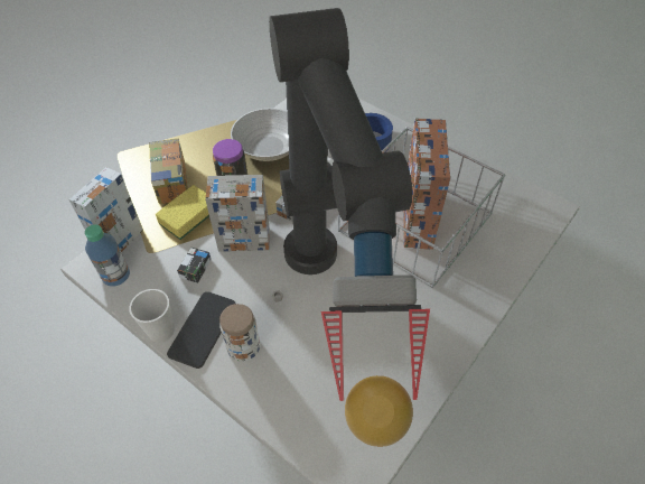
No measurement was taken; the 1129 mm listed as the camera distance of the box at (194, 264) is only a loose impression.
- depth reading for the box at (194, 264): 1115 mm
